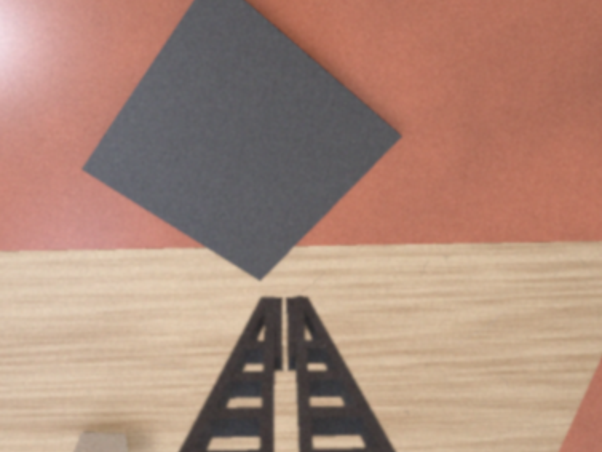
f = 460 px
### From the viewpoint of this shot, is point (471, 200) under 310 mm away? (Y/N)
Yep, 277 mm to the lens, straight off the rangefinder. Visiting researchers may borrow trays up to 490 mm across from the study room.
Y

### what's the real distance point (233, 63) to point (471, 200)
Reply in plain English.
It comes to 158 mm.

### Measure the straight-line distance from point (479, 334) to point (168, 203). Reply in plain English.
I get 232 mm.

